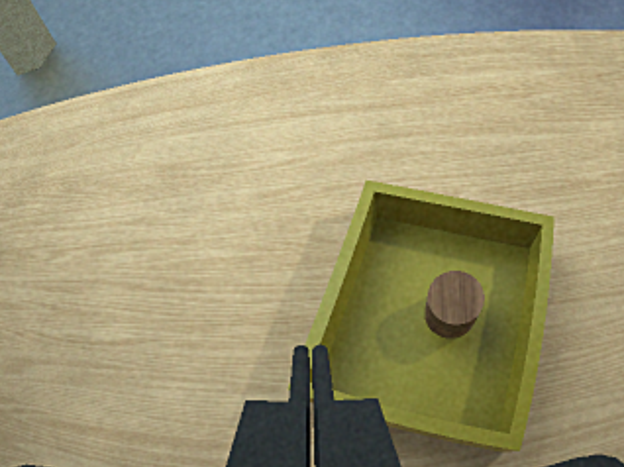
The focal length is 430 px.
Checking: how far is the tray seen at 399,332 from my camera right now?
26 centimeters.

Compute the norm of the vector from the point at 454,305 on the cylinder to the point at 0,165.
53.4 centimeters.

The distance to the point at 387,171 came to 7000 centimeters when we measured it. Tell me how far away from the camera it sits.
About 32.8 centimeters, going by the photo. Is 7000 centimeters a typo?

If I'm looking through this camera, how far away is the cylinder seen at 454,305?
23.2 centimeters.

